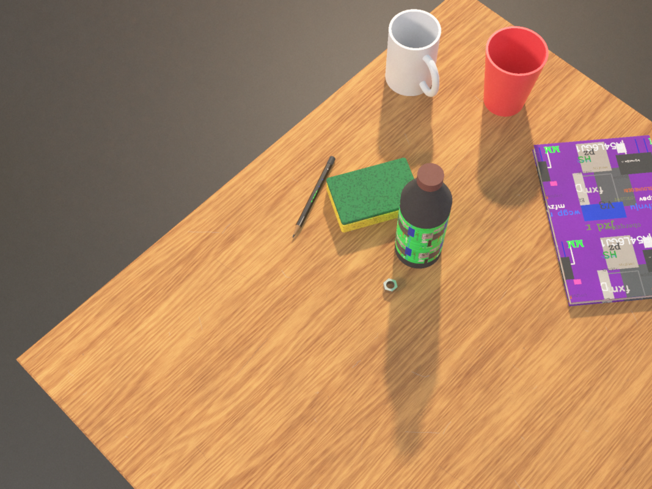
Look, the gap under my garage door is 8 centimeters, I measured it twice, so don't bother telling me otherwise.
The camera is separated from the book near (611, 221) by 119.2 centimeters.
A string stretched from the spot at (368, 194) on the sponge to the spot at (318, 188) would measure 7.2 centimeters.
